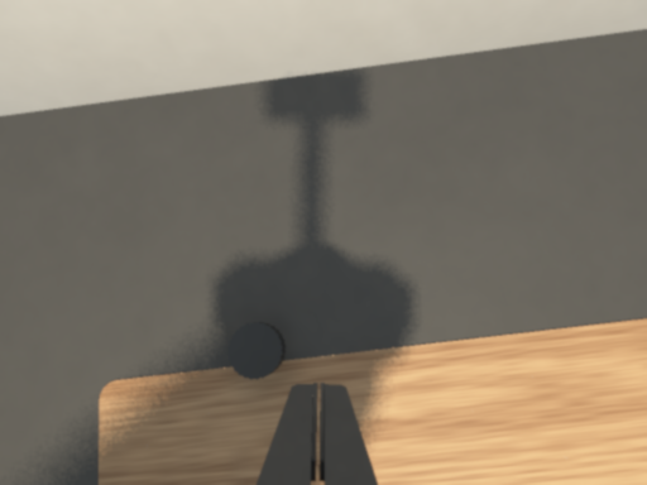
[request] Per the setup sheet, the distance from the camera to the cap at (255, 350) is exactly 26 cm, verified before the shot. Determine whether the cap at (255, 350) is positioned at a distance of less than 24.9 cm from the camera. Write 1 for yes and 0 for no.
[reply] 0
